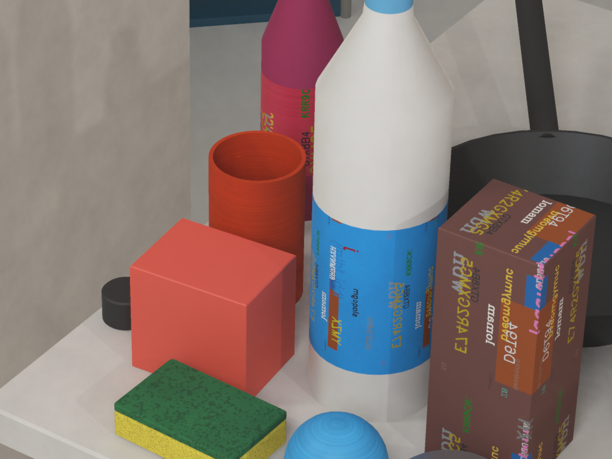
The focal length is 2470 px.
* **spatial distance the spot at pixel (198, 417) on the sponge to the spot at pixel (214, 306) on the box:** 0.08m.
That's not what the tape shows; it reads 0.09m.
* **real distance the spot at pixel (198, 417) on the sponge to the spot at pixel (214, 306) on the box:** 0.09m.
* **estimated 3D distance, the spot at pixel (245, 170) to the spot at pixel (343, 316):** 0.22m.
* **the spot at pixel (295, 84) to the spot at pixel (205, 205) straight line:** 1.89m.
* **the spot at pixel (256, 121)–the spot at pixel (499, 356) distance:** 2.41m.
